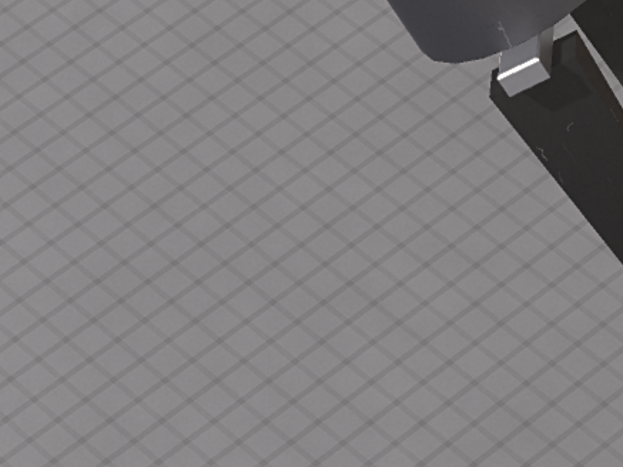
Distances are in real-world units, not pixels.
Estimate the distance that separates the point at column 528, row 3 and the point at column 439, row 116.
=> Looks like 9.7 inches.
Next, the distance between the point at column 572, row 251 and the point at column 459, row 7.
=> Estimated: 8.6 inches.
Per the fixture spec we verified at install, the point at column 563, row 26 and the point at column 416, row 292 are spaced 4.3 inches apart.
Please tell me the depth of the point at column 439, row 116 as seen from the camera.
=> It's 44.6 inches away.
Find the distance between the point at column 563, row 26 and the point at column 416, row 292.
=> It's 4.3 inches.
